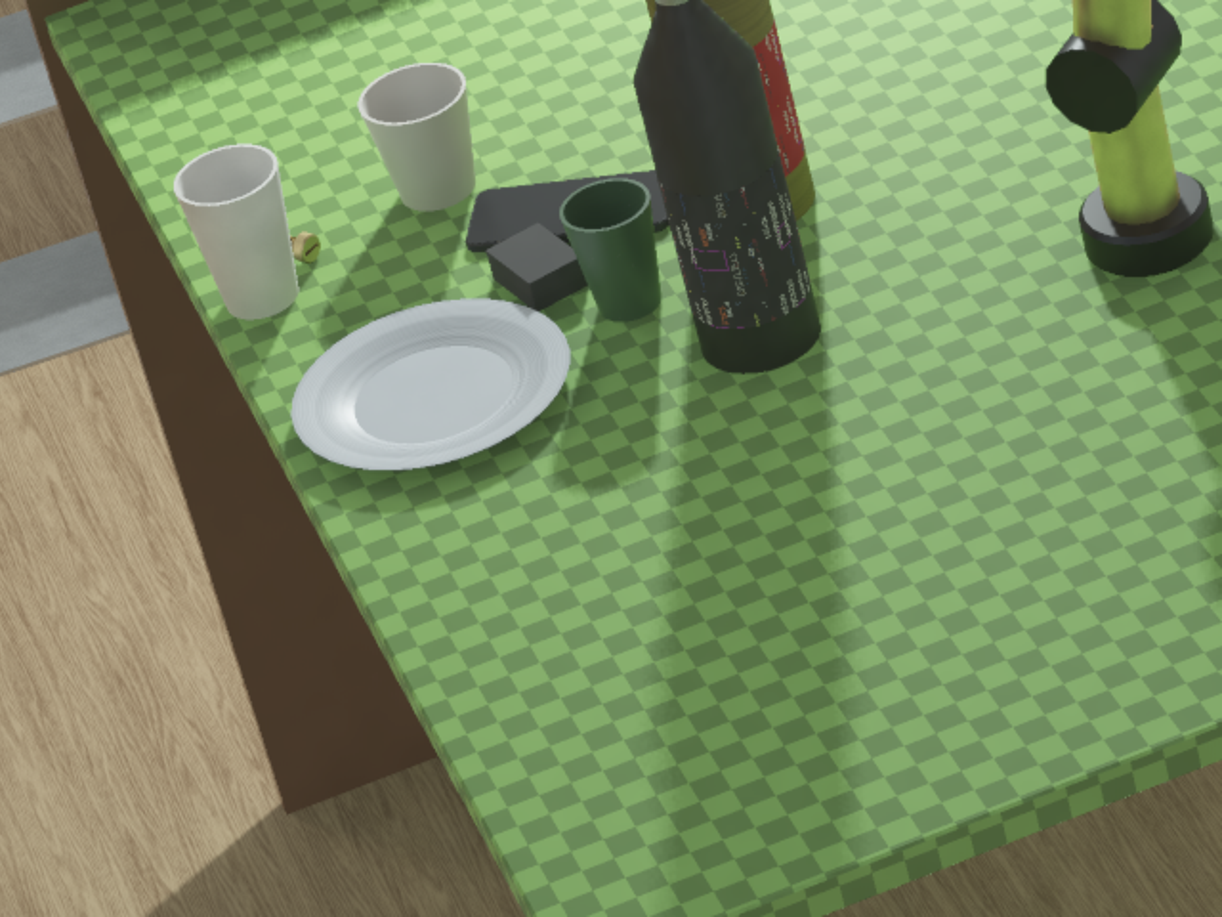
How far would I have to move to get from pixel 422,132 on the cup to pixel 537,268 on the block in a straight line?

about 16 centimetres

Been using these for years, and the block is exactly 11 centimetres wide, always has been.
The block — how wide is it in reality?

11 centimetres

